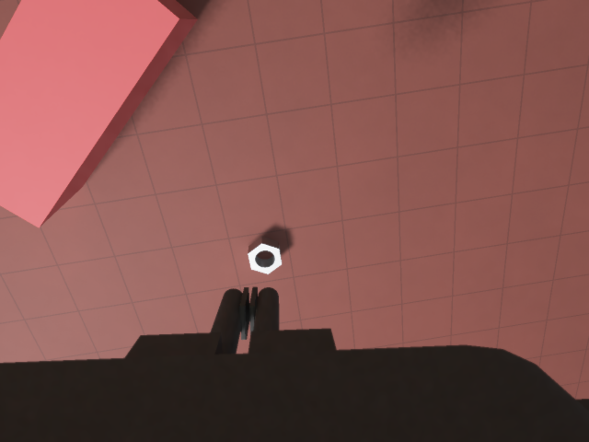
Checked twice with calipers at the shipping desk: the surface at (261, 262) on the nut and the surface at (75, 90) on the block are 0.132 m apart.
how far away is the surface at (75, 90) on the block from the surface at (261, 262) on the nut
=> 0.132 m
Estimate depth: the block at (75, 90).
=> about 0.157 m
